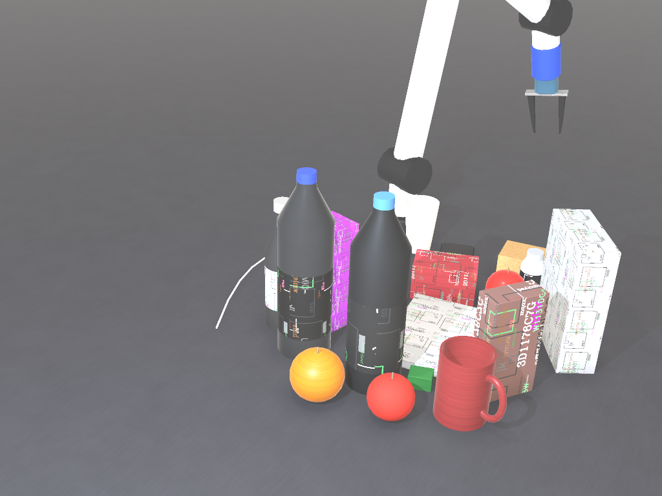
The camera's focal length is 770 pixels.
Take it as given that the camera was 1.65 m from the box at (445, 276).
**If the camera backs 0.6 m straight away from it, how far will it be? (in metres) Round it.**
2.25 m.

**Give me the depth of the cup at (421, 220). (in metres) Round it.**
1.83 m.

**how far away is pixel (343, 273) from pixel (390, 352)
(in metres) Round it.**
0.23 m.

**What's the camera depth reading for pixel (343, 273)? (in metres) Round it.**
1.52 m.

